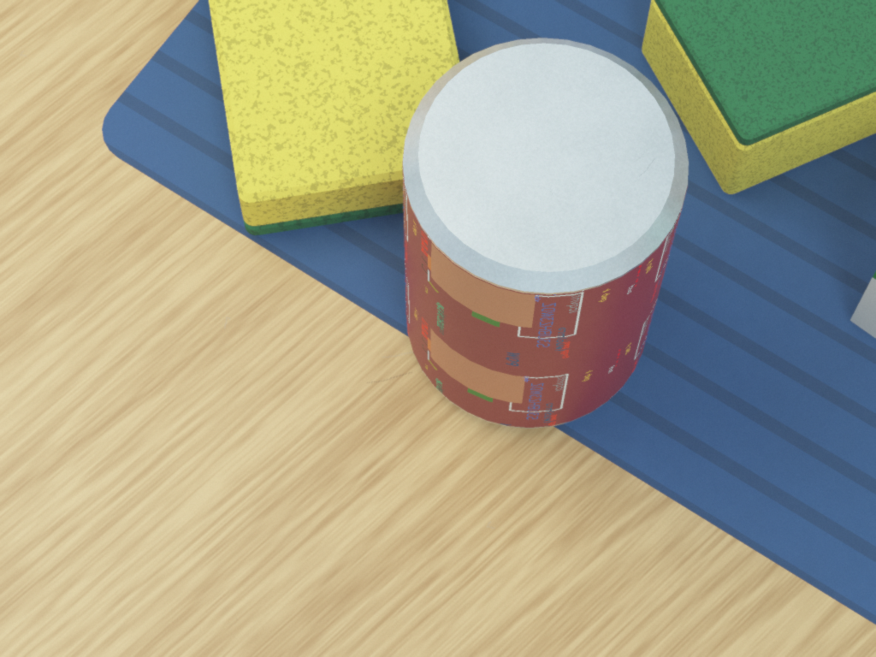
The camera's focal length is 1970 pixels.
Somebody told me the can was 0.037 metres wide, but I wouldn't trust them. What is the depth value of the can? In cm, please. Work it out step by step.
Actual size ≈ 7.3 cm
Endpoints: (402, 196), (665, 268)
Size in pixels = √((665 - 402)² + (268 - 196)²) = 273 px
Depth = focal length × actual size / size in pixels = 1970 × 7.3 / 273 = 52.7 cm
